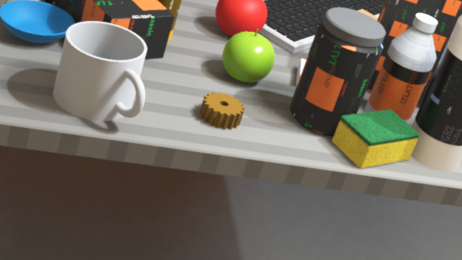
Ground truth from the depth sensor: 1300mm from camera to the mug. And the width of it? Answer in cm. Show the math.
Distance from the camera = 130.0 cm (given)
Endpoints: (59, 63), (140, 79)
Apparent size = sqrt((140 - 59)^2 + (79 - 63)^2) = 83 px
Focal length ≈ 850 px
Real size = distance from the camera * apparent size / focal length = 130.0 * 83 / 850 = 12.7 cm
